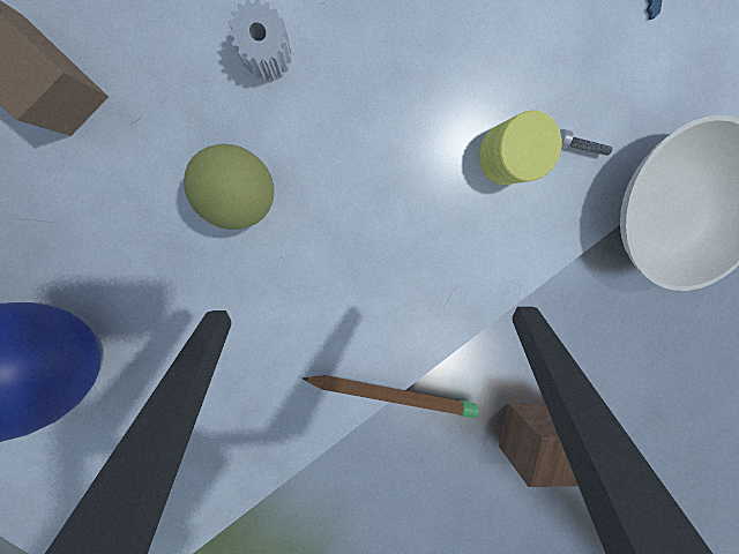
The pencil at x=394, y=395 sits 213 mm from the camera.
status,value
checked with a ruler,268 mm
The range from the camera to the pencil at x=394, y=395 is 268 mm.
